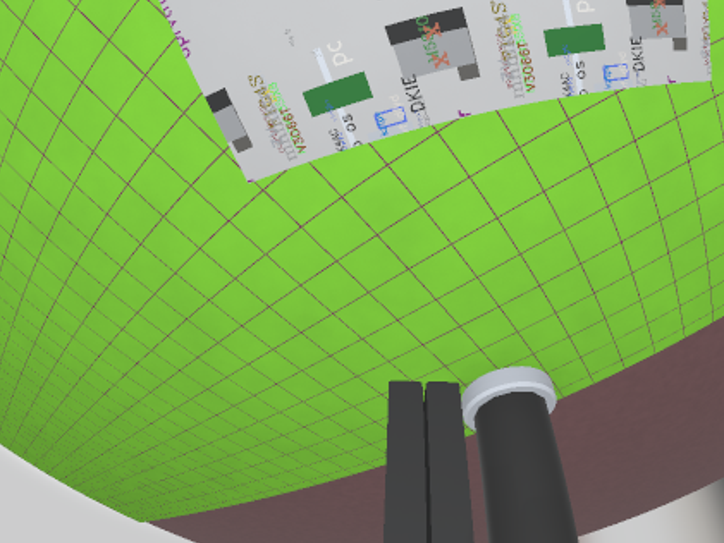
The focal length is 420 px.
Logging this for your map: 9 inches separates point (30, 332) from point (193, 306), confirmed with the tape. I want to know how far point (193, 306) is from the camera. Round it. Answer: 12 inches.
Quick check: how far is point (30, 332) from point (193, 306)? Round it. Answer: 9 inches.
